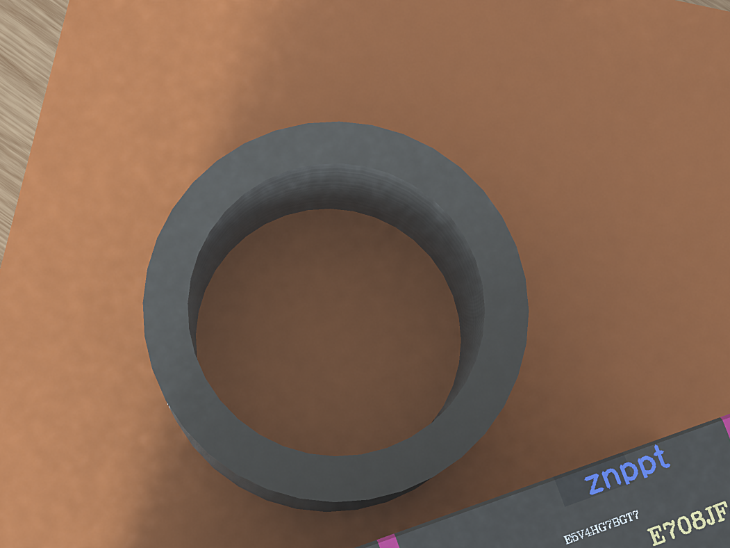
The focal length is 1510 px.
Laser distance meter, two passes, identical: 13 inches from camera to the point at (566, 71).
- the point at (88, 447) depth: 12.1 inches
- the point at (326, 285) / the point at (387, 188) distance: 1.2 inches
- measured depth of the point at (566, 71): 13 inches
